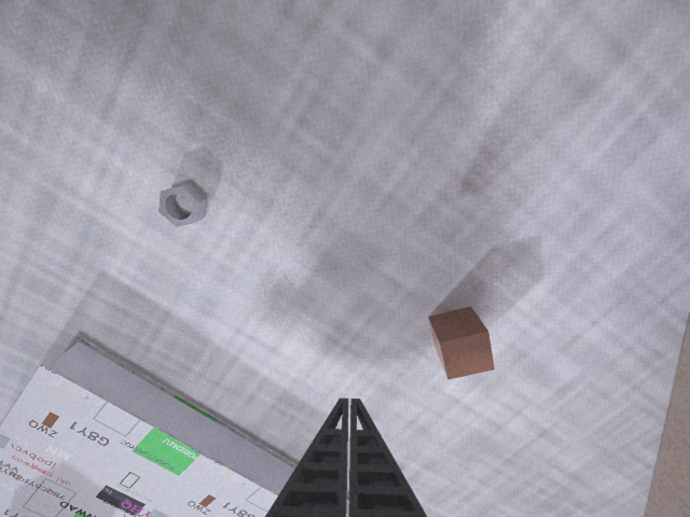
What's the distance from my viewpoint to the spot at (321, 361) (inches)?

Approximately 5.5 inches.

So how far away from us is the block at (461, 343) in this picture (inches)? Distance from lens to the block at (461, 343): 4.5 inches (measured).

4.5 inches.

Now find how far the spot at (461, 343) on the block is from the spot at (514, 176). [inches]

Approximately 2.4 inches.

